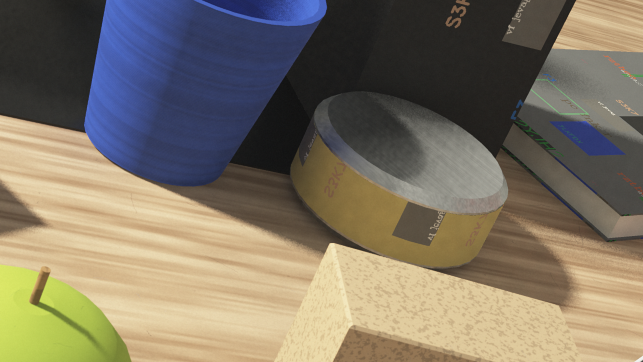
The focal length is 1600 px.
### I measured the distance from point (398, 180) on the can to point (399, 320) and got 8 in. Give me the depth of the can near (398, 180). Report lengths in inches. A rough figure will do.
23 in.

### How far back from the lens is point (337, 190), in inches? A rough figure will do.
The depth is 24 in.

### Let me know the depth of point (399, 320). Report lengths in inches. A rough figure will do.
Depth: 15 in.

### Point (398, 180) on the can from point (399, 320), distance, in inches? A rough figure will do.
It's 8 in, as stated.

